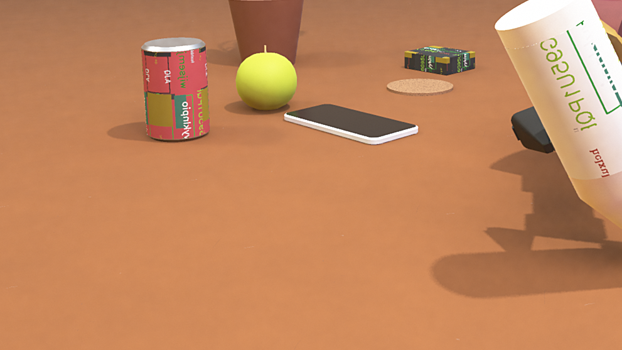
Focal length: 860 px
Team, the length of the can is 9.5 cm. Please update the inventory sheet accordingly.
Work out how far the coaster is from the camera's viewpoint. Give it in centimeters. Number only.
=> 94.9
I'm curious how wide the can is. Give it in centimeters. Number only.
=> 5.7
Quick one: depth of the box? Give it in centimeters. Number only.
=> 102.3
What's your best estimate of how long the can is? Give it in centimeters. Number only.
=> 9.5
